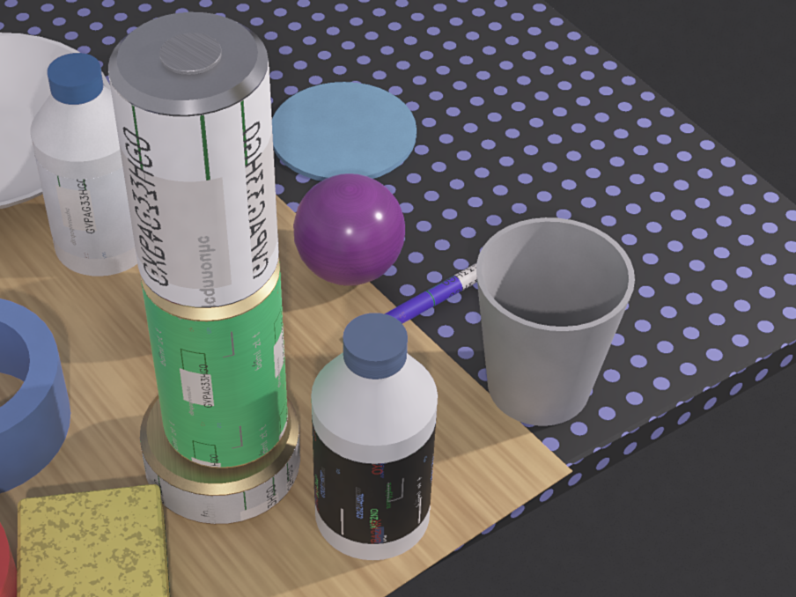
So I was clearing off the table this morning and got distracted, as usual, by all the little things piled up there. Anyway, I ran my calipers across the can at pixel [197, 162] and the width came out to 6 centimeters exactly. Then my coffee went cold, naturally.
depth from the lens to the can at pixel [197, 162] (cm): 58
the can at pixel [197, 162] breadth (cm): 6
